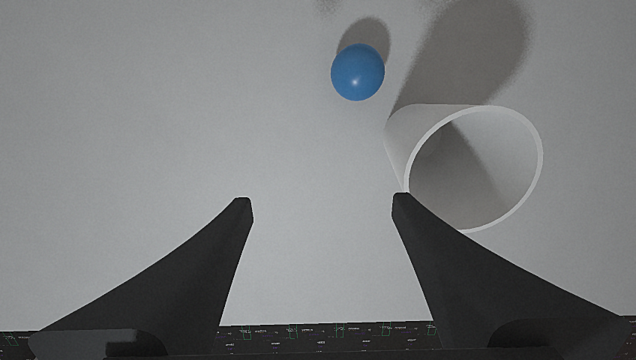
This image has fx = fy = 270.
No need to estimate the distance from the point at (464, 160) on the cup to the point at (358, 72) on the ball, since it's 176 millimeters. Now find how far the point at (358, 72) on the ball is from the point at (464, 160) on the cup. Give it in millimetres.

176 millimeters, going by the figure you gave.

